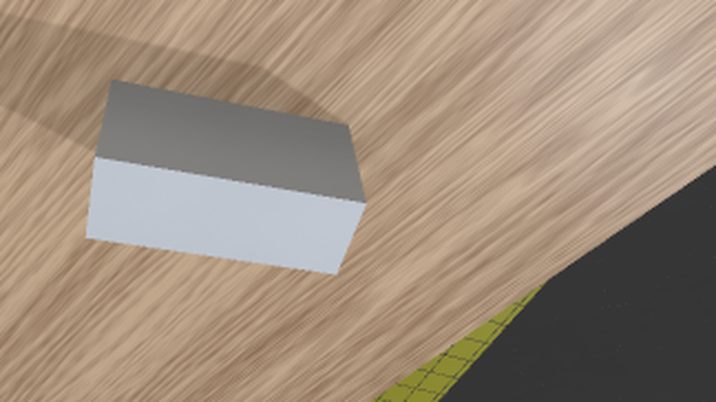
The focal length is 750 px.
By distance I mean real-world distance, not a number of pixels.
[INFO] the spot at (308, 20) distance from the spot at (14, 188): 12 cm.
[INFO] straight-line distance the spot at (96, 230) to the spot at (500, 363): 168.4 cm.
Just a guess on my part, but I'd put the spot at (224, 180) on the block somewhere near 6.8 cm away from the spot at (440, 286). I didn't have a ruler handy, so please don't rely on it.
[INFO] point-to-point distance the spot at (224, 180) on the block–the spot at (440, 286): 13.3 cm.
